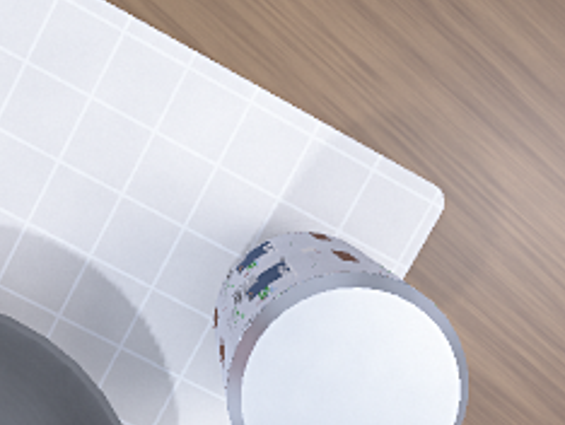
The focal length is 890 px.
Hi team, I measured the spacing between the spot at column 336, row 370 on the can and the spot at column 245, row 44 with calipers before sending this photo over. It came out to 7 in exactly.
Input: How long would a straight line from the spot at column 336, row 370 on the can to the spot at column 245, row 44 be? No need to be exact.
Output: 7 in
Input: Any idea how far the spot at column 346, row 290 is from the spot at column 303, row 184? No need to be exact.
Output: 5 in
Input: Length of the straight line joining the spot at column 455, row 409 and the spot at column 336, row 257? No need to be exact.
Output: 3 in
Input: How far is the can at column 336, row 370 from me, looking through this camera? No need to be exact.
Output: 12 in
